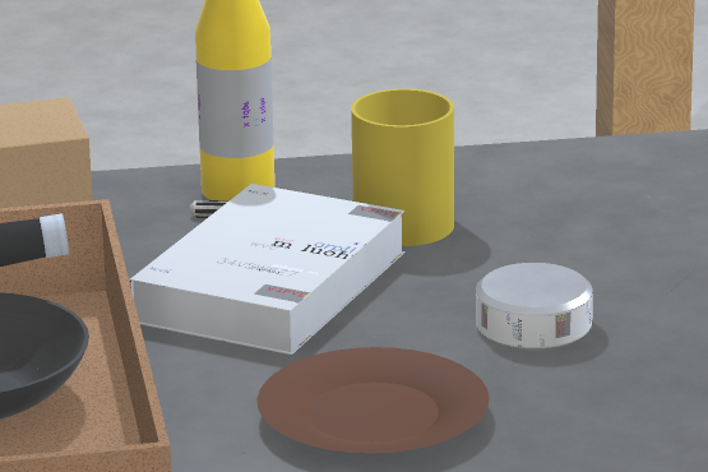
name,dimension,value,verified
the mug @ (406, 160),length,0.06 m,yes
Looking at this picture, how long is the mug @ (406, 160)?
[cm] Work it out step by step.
True size = 6.0 cm, as given
No estimate is needed, so the answer is 6.0 cm.
